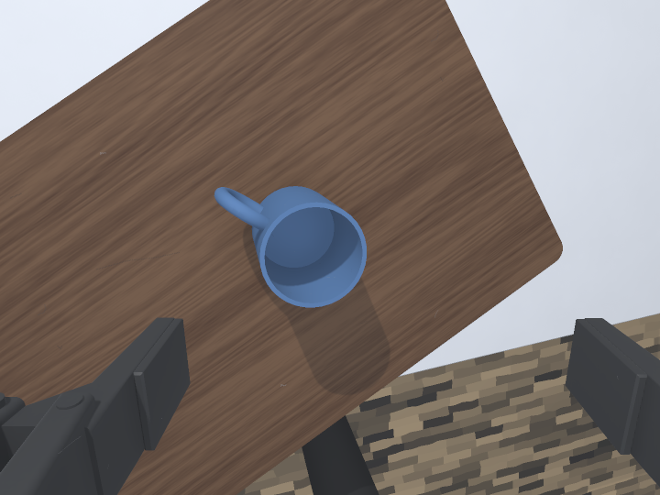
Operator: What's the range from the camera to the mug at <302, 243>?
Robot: Around 38 centimeters
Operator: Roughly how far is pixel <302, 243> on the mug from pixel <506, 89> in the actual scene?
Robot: Around 21 centimeters
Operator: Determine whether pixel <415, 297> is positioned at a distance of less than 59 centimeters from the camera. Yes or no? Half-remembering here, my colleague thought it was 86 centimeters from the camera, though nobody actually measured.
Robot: Yes
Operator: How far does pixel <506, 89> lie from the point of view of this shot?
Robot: Around 39 centimeters
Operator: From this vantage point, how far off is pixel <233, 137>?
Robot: Around 35 centimeters
